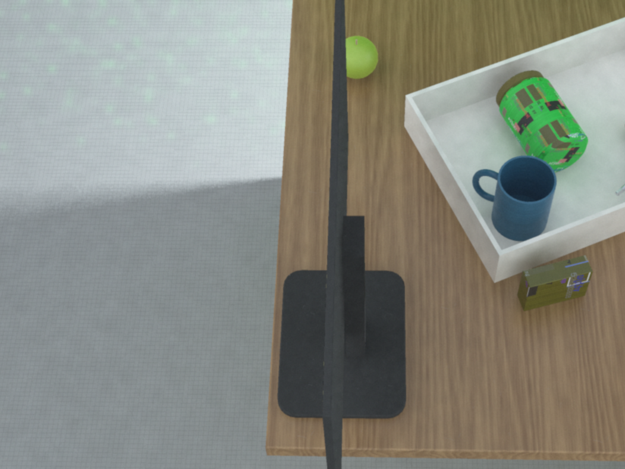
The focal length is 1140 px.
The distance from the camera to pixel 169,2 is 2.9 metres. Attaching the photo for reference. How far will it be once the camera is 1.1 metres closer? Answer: That would be 1.8 metres.
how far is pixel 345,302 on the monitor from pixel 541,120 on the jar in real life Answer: Straight line: 0.45 metres.
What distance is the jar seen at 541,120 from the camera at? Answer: 1.64 metres from the camera.
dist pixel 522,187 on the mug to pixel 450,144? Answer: It comes to 0.14 metres.
